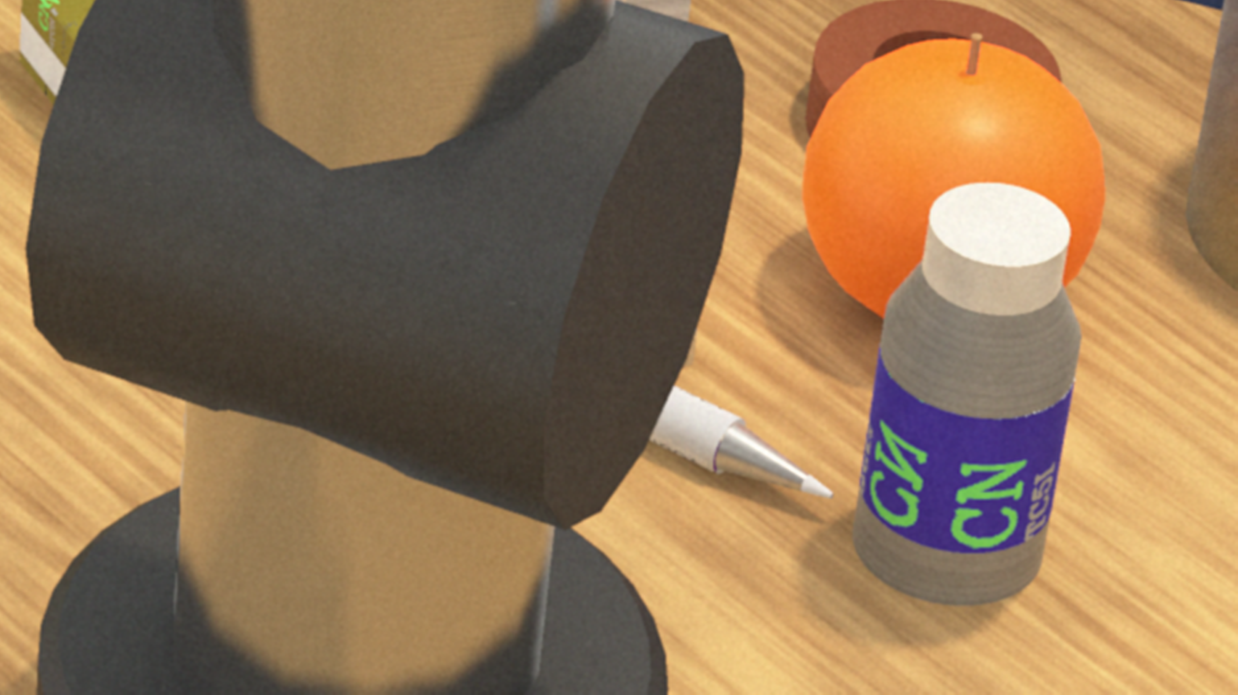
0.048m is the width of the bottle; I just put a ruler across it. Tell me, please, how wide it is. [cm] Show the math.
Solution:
Physical size ~ 4.8 cm (your figure)
No estimate is needed, so the answer is 4.8 cm.
